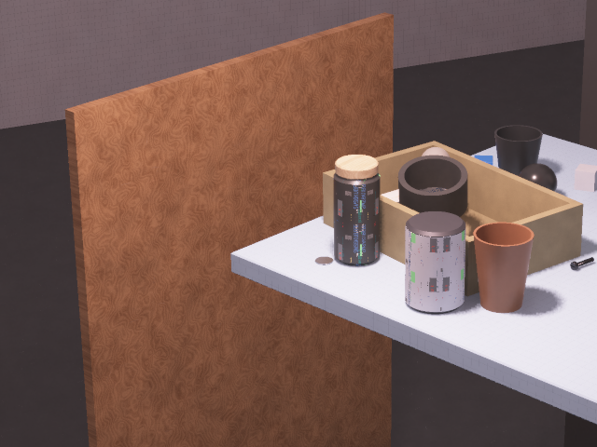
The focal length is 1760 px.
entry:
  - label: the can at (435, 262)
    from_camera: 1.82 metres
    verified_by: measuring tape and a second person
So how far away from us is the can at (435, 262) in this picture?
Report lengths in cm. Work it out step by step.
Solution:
Distance from the camera = 182.0 cm (your figure)
Answer: 182.0 cm
